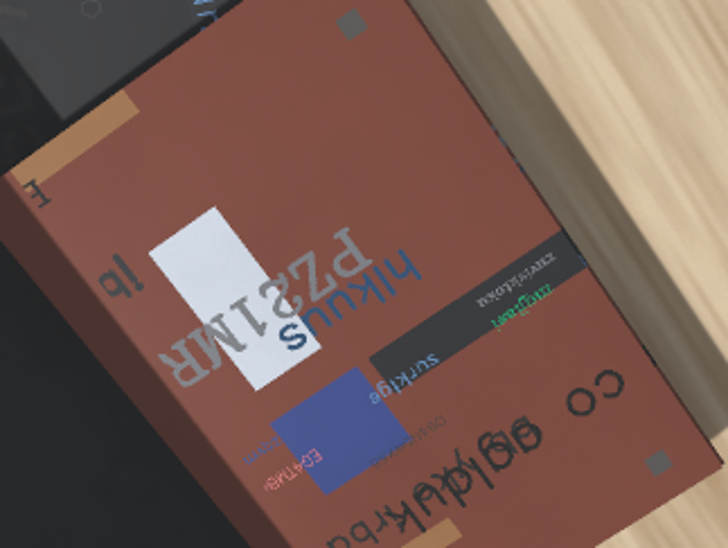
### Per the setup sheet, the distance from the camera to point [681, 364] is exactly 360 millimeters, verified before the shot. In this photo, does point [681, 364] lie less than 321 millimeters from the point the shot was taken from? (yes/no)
no

